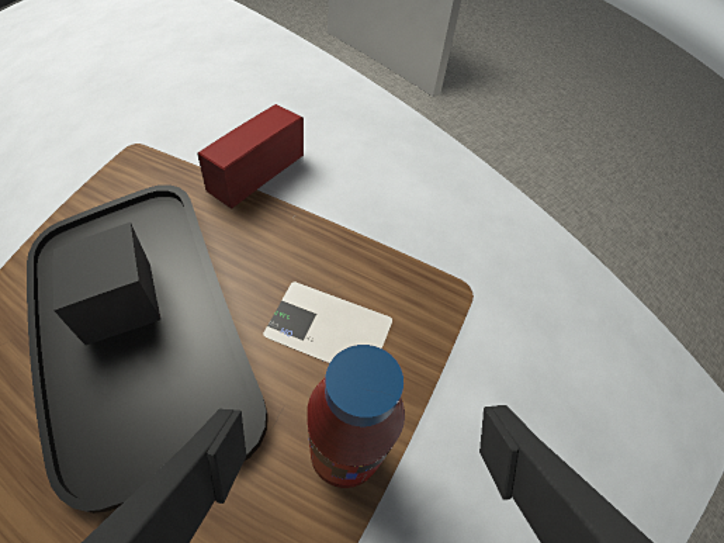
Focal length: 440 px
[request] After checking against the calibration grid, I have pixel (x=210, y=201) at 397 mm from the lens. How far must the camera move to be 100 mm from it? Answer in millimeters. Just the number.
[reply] 297
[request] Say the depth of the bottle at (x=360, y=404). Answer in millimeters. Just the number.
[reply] 158
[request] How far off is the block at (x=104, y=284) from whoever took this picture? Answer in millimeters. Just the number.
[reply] 269
